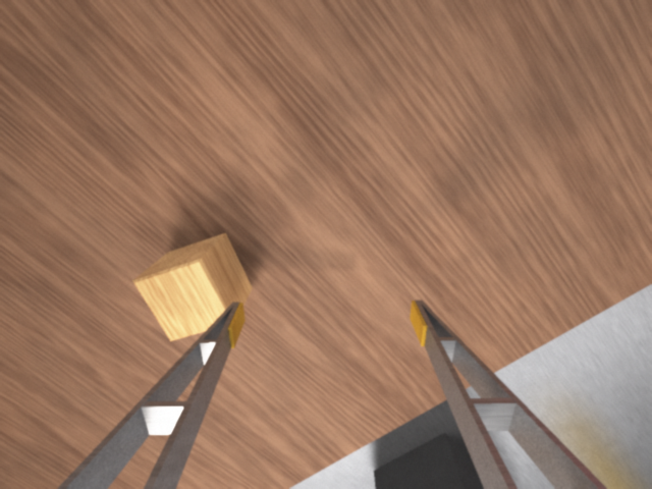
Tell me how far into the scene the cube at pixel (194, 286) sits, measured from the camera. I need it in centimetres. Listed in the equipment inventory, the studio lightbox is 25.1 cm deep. 17.2
